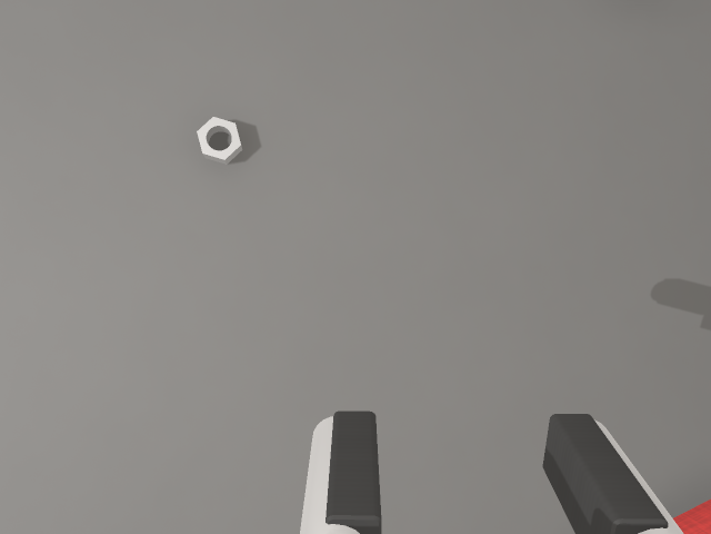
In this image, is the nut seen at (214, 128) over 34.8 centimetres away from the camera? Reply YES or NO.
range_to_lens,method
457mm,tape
YES.
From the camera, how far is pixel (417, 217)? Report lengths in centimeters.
It's 49.3 centimetres away.
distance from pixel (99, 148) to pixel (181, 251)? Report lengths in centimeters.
It comes to 11.3 centimetres.
